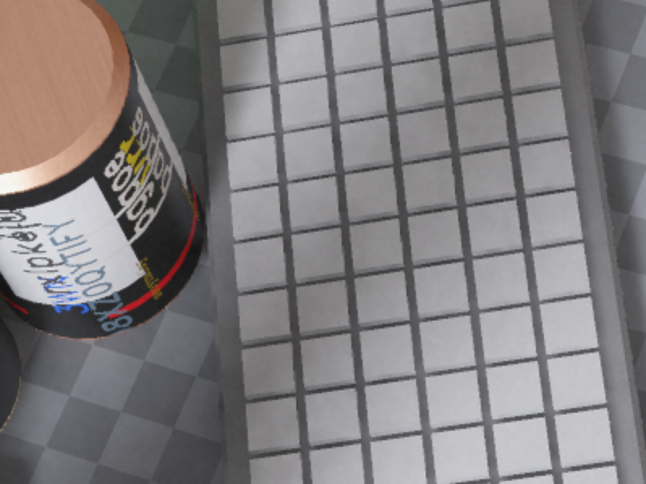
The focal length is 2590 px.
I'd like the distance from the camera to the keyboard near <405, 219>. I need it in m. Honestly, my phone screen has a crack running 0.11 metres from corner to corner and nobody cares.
0.83 metres
